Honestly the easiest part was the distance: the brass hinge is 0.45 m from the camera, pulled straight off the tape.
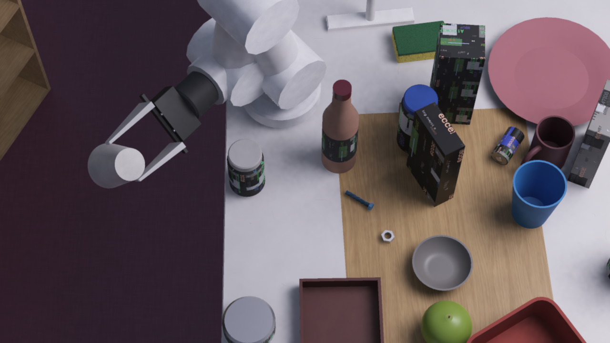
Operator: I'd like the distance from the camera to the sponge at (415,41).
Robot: roughly 2.21 m
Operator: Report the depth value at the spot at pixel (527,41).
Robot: roughly 2.24 m
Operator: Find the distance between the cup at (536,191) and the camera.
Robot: roughly 2.08 m
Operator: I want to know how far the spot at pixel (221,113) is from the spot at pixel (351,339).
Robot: roughly 1.27 m
